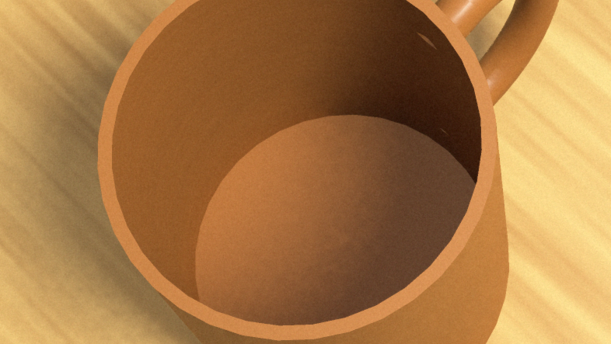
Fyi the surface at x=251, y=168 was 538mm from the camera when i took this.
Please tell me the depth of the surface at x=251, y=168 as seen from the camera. 538mm
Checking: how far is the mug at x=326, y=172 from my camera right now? 535mm
